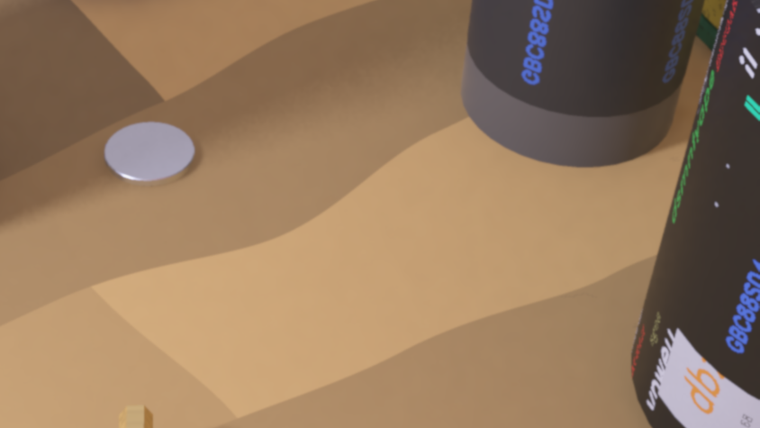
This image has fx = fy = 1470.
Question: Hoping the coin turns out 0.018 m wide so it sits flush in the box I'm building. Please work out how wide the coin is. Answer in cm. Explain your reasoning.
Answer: Depth: about 33.5 cm
Edge pixels: (104, 154), (194, 154)
Size in pixels = 194 - 104 = 90 px
True size = depth * size in pixels / focal length = 33.5 * 90 / 1470 = 2.1 cm
